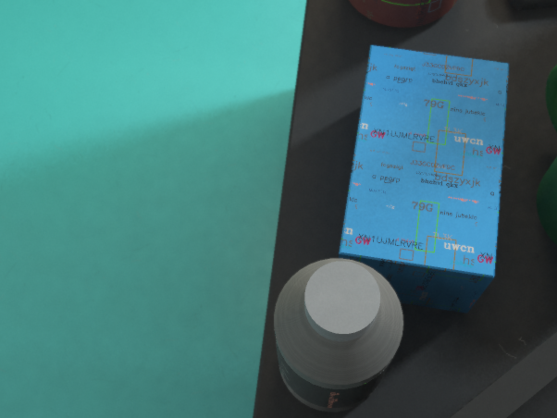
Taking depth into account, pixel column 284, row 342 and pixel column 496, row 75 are 183 mm apart.
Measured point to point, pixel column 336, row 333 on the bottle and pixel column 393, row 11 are 247 mm apart.
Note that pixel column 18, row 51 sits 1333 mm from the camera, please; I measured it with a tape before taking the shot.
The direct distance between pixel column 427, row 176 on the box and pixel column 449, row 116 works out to 36 mm.
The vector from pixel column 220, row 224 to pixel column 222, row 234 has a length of 17 mm.
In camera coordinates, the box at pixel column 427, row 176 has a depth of 382 mm.
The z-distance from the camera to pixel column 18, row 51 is 1333 mm.
